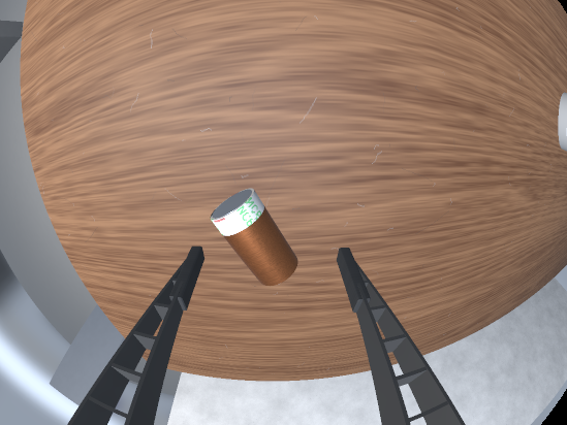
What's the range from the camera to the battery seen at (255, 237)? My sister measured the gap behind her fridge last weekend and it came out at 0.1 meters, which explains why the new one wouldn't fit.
0.128 meters
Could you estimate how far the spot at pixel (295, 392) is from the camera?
0.419 meters
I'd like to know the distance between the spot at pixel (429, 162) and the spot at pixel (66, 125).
0.304 meters
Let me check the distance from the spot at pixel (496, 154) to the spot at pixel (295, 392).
0.599 meters
